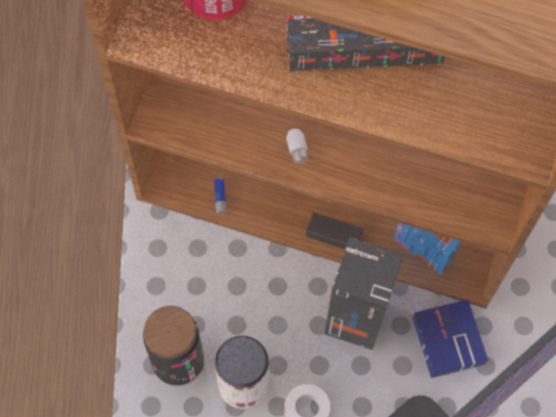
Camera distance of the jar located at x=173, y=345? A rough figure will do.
It's about 1.4 metres away.
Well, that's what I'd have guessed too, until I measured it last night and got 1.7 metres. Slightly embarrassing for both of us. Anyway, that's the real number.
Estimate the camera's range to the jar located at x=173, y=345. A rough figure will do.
The camera is 1.7 metres from the jar located at x=173, y=345.
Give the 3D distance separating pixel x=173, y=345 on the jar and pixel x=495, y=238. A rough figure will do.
0.5 metres
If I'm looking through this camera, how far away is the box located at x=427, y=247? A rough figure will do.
1.9 metres.
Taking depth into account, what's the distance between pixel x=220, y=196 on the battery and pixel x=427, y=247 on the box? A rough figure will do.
Straight line: 0.4 metres.
